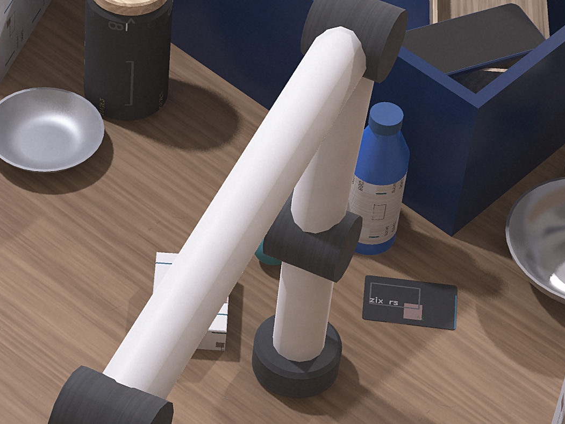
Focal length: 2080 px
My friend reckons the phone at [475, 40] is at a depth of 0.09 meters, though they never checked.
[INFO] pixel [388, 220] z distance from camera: 1.92 meters
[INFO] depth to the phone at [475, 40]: 2.09 meters
